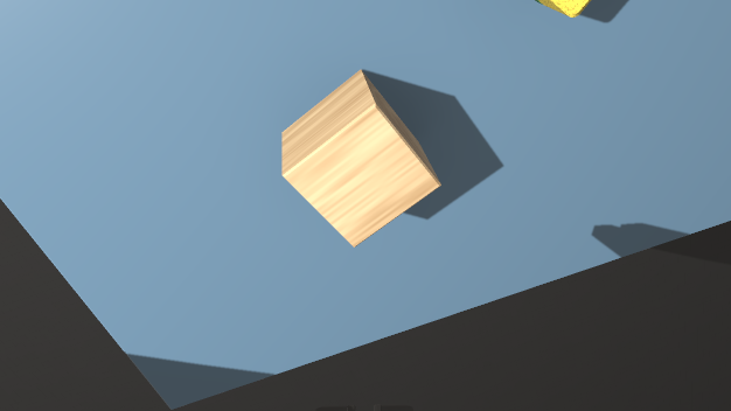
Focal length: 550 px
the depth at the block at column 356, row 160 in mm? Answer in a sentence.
The block at column 356, row 160 is at a depth of 215 mm.
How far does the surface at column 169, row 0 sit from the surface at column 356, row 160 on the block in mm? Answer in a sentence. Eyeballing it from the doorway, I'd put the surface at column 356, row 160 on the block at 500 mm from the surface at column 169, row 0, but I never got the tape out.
The 3D distance between the surface at column 356, row 160 on the block and the surface at column 169, row 0 comes to 99 mm.
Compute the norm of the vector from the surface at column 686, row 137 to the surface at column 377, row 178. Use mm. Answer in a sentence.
The distance from the surface at column 686, row 137 to the surface at column 377, row 178 is 176 mm.
